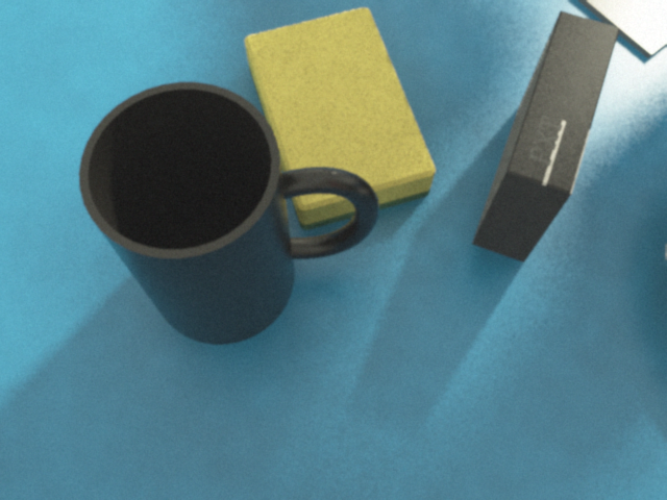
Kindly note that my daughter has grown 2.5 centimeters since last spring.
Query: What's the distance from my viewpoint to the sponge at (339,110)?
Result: about 34.3 centimeters
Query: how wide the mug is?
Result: about 6.9 centimeters
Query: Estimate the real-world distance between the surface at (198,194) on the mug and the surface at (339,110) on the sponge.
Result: about 7.8 centimeters
